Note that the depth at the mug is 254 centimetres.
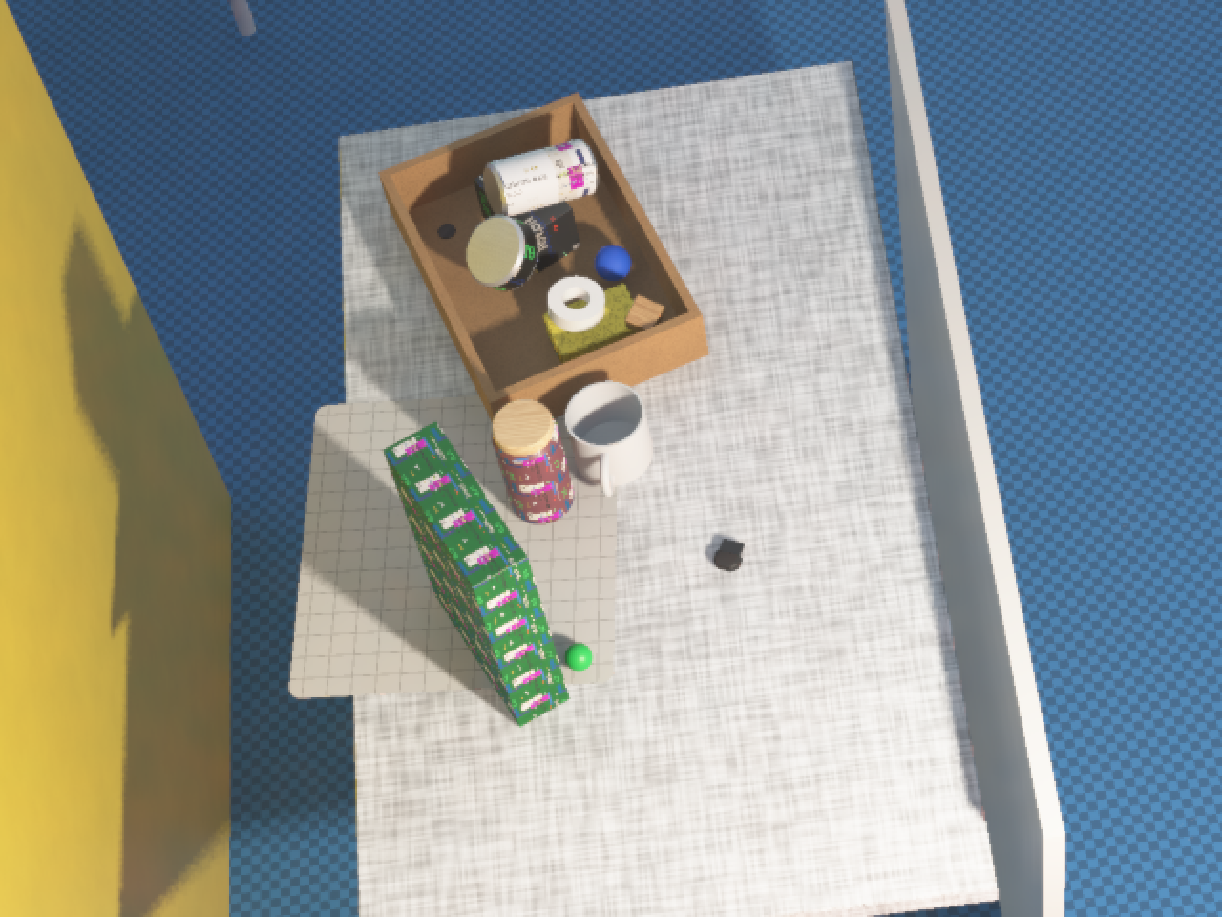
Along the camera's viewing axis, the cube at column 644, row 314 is 254 centimetres out.
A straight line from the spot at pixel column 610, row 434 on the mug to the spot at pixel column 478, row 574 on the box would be 39 centimetres long.
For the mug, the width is 7 centimetres.
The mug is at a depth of 254 centimetres.
